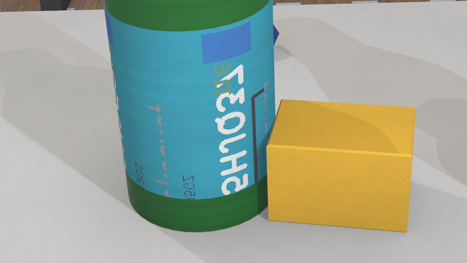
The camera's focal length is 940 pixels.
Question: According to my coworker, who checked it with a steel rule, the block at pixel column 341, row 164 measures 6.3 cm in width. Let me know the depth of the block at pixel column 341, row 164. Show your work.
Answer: Real size ≈ 6.3 cm (as stated)
Opposite edges: (267, 160), (411, 169)
Apparent size = sqrt((411 - 267)^2 + (169 - 160)^2) = 144 px
Depth = focal length * real size / apparent size = 940 * 6.3 / 144 = 41.1 cm
